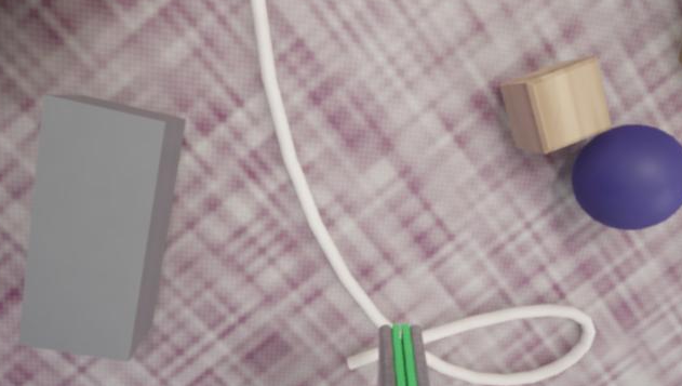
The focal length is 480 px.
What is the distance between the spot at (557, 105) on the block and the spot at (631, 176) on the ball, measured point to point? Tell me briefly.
Somewhere around 3.5 cm.

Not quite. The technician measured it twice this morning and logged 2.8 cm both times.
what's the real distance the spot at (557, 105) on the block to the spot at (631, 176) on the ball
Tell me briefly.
It's 2.8 cm, as stated.

